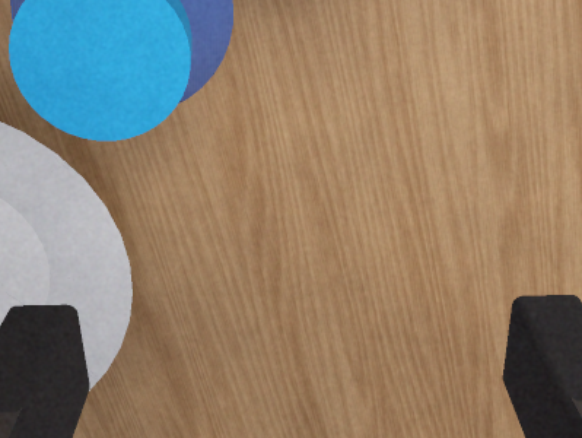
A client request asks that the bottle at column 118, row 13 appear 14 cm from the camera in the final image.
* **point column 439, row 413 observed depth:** 34 cm
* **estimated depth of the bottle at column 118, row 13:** 12 cm
